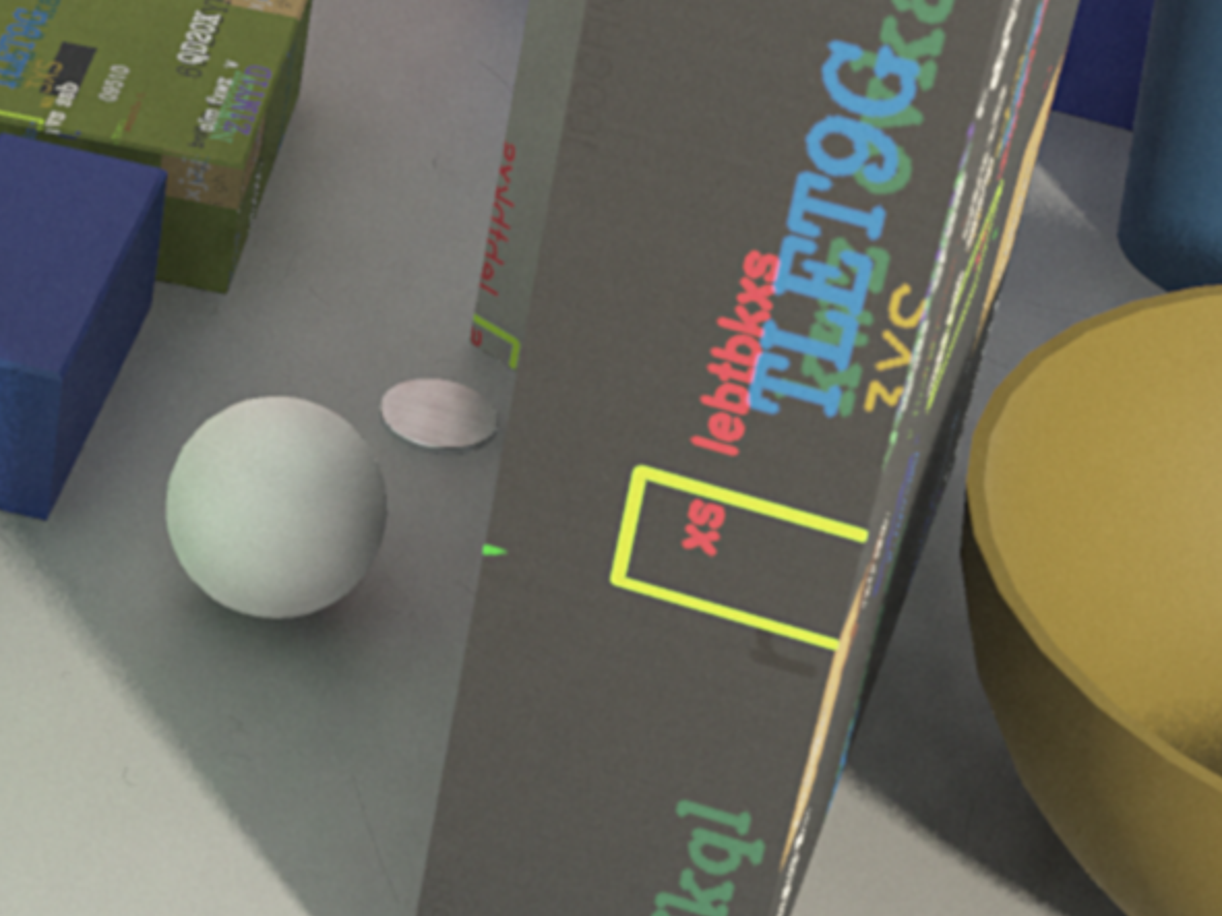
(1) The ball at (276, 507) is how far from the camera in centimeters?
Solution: 71.7cm.
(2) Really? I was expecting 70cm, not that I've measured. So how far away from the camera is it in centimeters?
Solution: 71.7cm.
